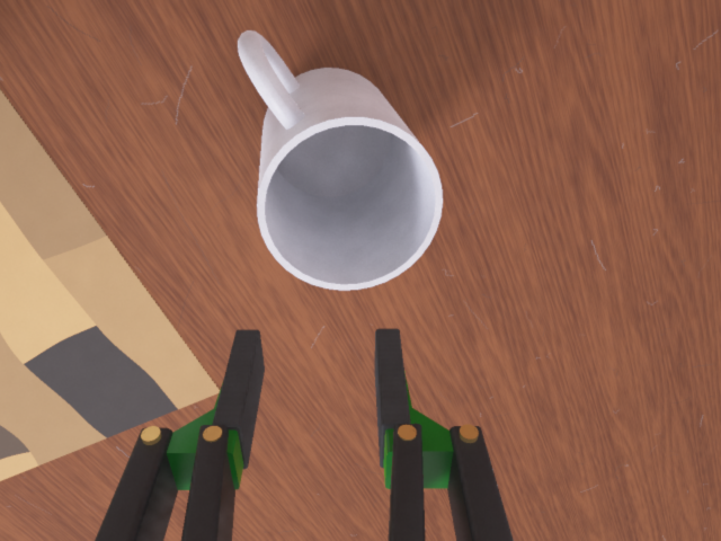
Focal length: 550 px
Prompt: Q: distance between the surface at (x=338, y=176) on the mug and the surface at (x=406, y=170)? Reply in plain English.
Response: In the real scene, the surface at (x=338, y=176) on the mug and the surface at (x=406, y=170) are separated by 5.8 cm, point to point.

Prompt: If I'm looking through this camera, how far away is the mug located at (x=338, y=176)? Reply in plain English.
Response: The mug located at (x=338, y=176) is at a depth of 33 cm.

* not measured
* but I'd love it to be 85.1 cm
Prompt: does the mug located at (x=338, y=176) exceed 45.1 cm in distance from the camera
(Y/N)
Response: N

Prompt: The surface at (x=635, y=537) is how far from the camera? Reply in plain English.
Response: The depth of the surface at (x=635, y=537) is 56.6 cm.

